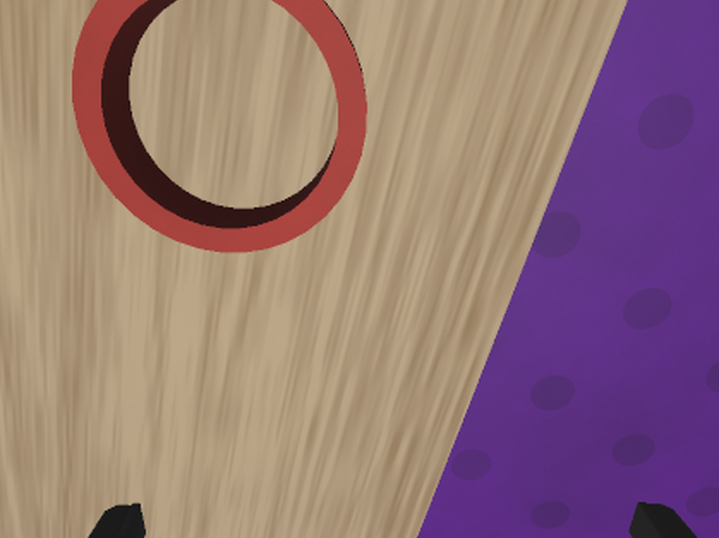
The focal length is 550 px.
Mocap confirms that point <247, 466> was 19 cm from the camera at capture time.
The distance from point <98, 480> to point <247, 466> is 5.5 cm.
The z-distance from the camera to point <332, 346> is 17.1 cm.
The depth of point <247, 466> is 19 cm.
